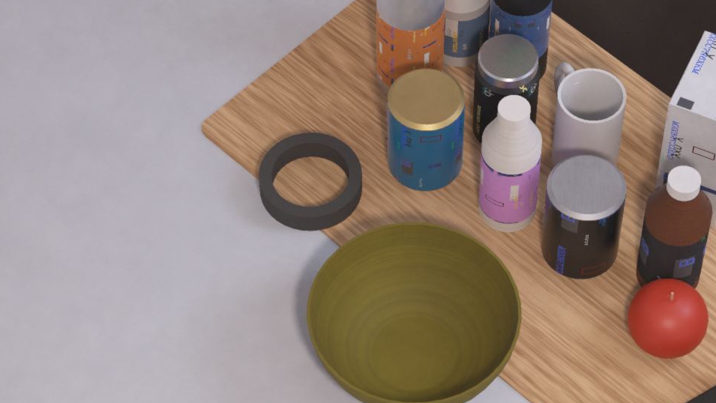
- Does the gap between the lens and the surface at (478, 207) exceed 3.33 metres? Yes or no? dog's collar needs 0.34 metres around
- No
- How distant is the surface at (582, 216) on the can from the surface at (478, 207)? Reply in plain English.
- The straight-line distance between the surface at (582, 216) on the can and the surface at (478, 207) is 0.16 metres.
